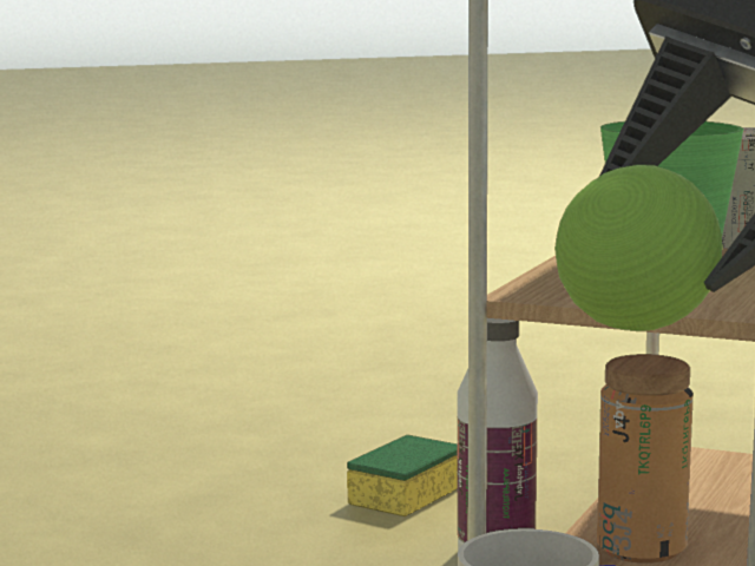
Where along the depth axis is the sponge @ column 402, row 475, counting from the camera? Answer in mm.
1242
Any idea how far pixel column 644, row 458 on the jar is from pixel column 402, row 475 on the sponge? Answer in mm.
218
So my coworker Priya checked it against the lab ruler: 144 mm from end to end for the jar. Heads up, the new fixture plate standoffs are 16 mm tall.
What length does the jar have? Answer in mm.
144
